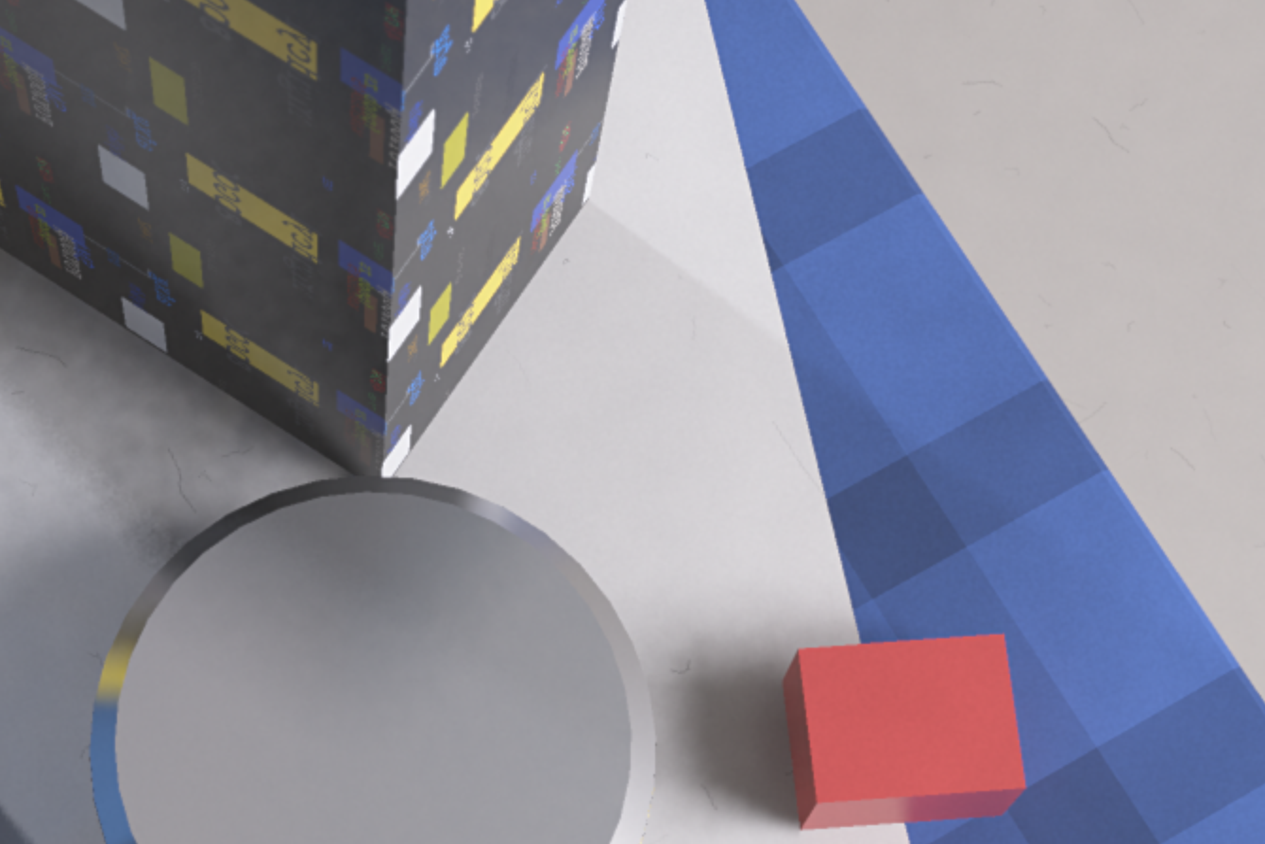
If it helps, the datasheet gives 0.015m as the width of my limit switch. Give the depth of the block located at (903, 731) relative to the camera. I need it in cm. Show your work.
Real size: about 3.5 cm
Endpoints: (790, 740), (1016, 723)
Size in pixels = sqrt((1016 - 790)^2 + (740 - 723)^2) = 227 px
Focal length: about 3380 px
Distance from the camera = focal length * real size / size in pixels = 3380 * 3.5 / 227 = 52.1 cm
